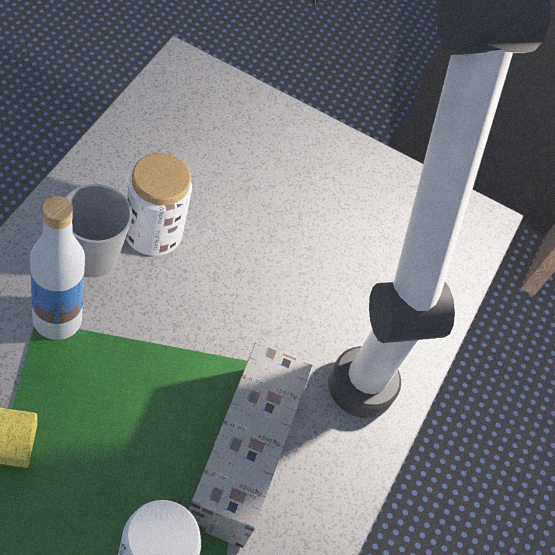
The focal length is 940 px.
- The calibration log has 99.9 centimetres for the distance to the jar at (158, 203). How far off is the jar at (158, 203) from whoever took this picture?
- 99.9 centimetres
